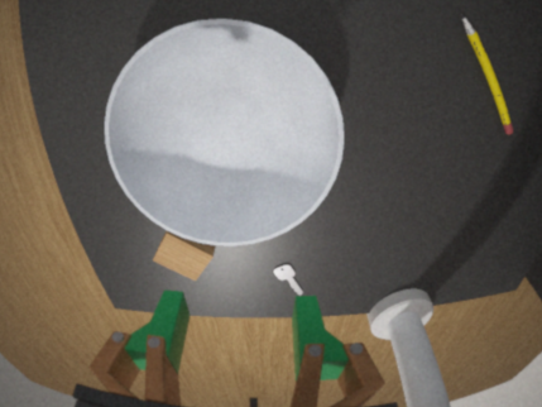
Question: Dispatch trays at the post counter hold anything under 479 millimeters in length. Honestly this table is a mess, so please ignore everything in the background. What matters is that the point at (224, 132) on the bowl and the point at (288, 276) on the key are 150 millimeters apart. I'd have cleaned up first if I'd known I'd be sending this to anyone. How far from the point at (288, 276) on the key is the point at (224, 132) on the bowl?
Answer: The stated value is 150 millimeters.

